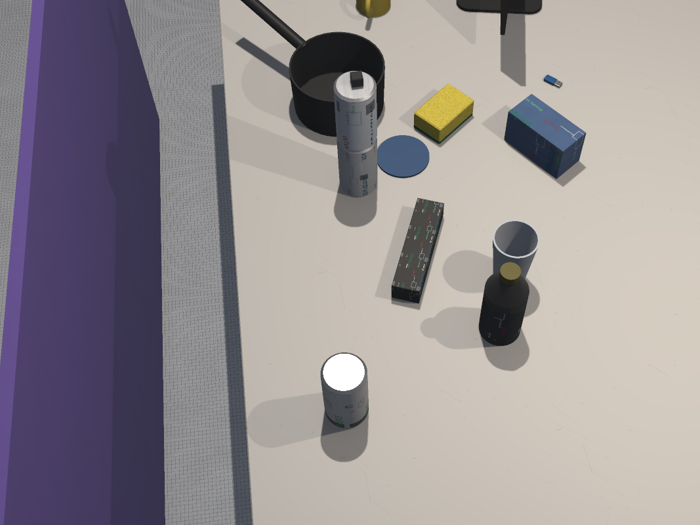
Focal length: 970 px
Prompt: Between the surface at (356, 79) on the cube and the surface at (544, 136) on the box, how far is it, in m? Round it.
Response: 0.4 m

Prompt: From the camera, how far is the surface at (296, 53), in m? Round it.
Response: 1.7 m

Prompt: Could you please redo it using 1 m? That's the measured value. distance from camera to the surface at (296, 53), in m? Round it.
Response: 1 m

